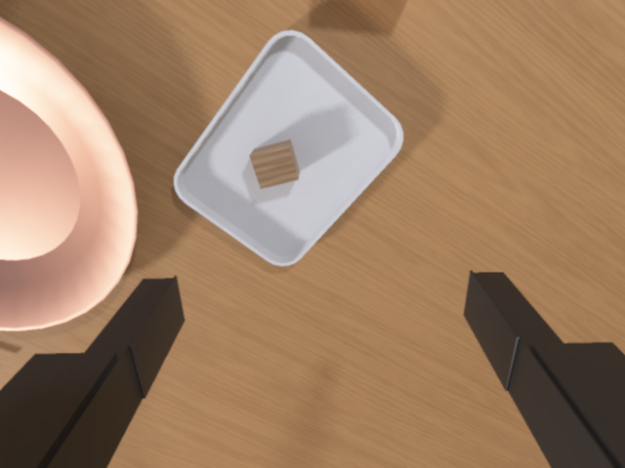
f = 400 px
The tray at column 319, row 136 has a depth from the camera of 25 centimetres.
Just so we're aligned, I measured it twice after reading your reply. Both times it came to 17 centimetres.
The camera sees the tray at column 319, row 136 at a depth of 17 centimetres.
